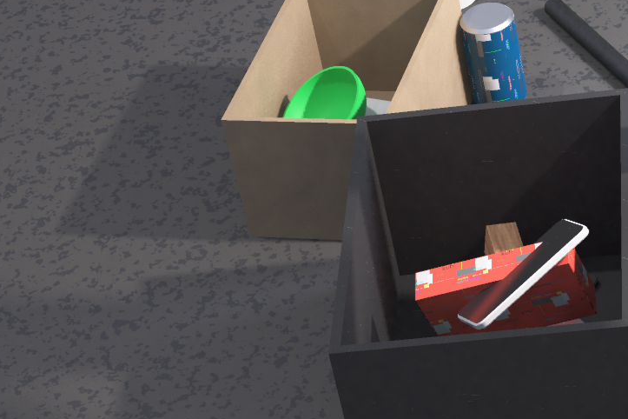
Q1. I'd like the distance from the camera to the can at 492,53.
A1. 10.8 ft.

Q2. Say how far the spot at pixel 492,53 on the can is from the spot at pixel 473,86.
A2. 0.2 ft.

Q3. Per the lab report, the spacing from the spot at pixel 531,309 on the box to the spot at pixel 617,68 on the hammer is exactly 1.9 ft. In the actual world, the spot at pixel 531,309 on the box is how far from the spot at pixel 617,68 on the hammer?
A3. 1.9 ft.

